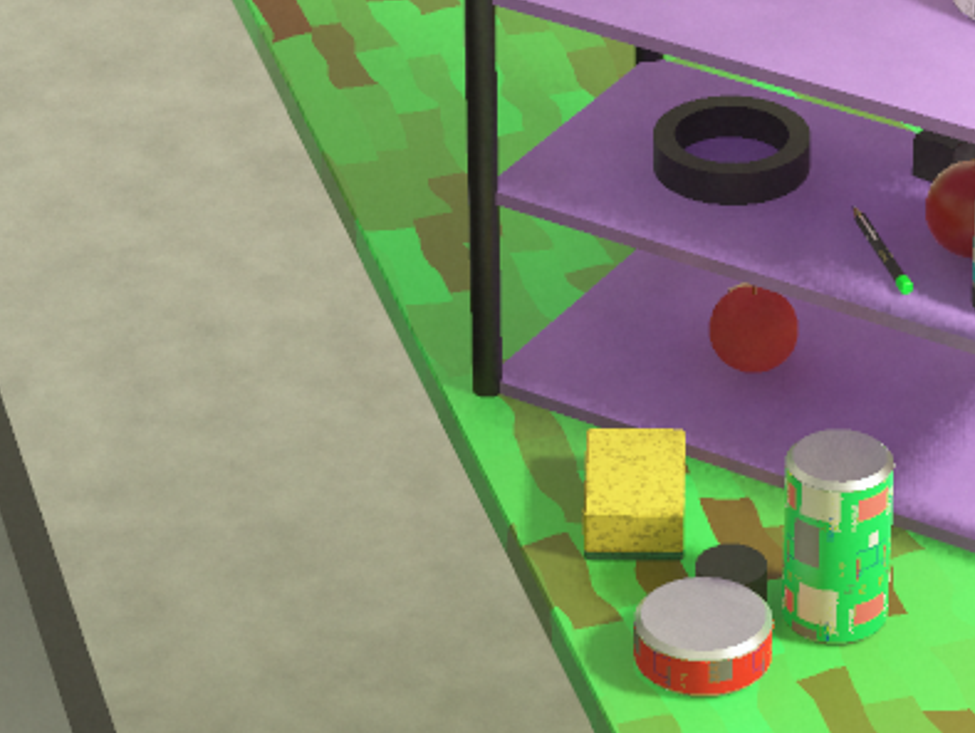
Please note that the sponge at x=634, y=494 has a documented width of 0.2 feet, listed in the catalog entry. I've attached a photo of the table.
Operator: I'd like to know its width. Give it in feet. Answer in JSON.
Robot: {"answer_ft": 0.2}
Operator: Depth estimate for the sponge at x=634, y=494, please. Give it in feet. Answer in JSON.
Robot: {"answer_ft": 8.5}
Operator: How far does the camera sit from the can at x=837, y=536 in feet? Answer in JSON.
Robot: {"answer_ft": 8.1}
